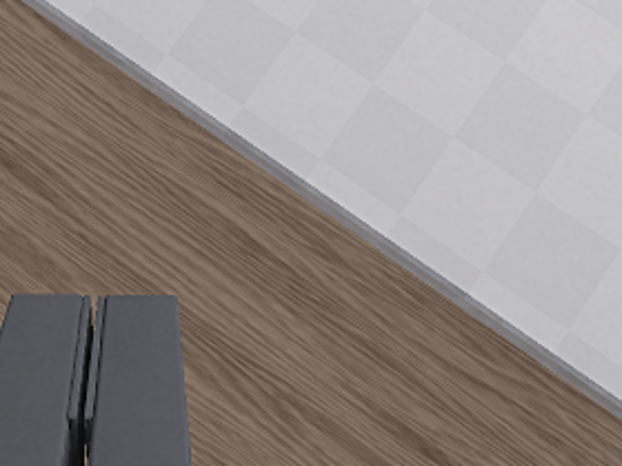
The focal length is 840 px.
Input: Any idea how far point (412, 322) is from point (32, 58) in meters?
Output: 0.614 m
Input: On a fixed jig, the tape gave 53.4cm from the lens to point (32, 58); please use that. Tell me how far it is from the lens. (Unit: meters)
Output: 0.534 m
